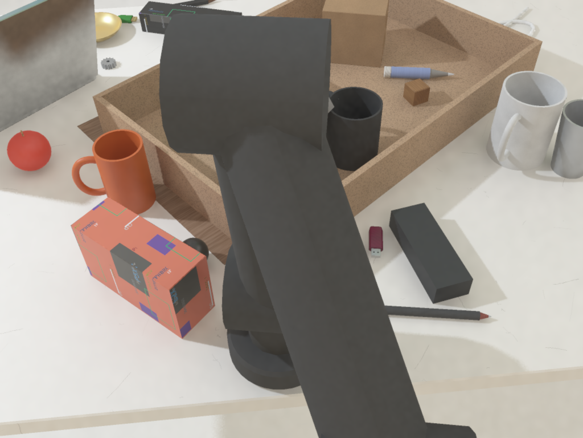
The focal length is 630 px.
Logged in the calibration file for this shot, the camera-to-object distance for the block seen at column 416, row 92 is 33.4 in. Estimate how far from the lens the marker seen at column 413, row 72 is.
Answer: 35.4 in
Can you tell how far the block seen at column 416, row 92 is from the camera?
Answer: 33.4 in
